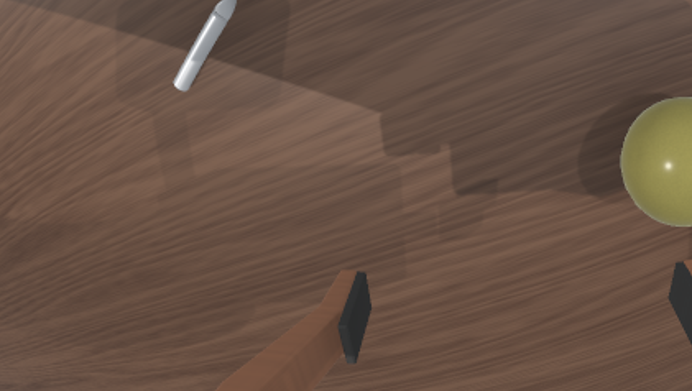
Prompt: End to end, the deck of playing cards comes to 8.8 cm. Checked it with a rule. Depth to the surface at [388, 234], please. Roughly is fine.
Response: Maybe 25 cm.

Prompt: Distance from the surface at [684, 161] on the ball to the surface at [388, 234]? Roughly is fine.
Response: That's roughly 14 cm.

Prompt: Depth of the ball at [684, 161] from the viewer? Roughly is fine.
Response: The depth is 15 cm.

